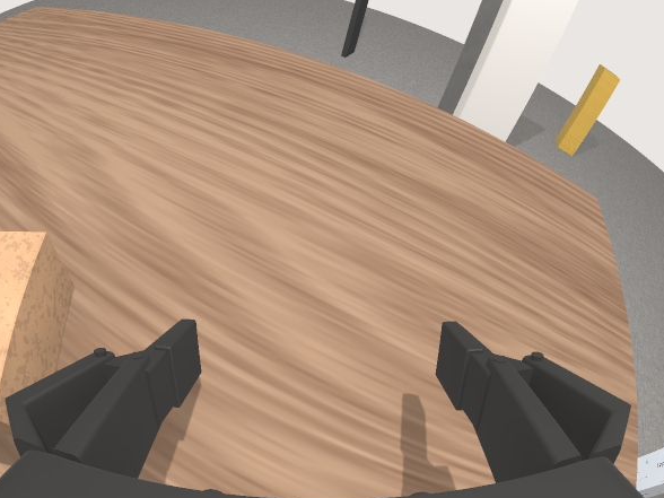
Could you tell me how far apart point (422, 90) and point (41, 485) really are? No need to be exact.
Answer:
It comes to 2.4 m.
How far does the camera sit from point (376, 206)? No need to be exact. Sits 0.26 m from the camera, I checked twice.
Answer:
0.26 m, as you mentioned.
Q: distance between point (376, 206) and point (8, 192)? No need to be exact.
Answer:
0.28 m
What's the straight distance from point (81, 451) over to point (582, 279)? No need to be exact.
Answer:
Straight line: 0.35 m.
